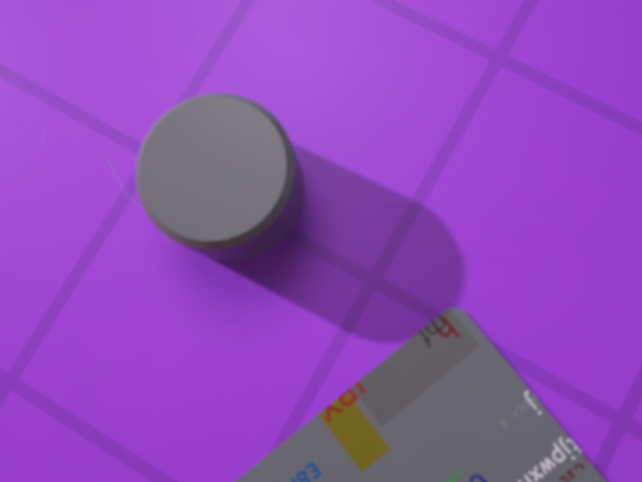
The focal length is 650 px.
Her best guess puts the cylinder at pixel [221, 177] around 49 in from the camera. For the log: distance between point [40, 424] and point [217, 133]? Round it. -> 3 in
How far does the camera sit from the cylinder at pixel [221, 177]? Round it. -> 5 in
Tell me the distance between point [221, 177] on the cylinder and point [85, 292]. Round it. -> 2 in
